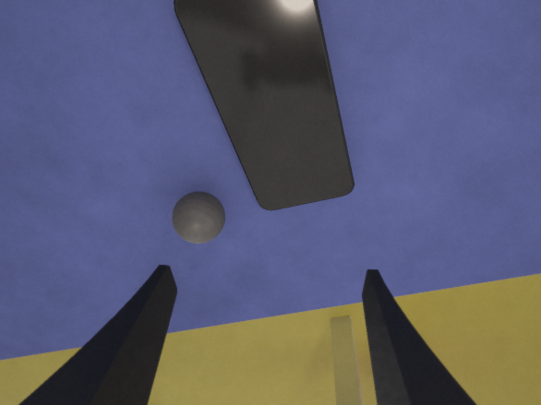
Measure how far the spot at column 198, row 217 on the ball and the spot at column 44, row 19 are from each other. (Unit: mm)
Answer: 147
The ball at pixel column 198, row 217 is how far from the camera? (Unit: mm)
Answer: 228
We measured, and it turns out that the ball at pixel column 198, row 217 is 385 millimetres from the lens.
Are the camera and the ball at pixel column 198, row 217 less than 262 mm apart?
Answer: No.
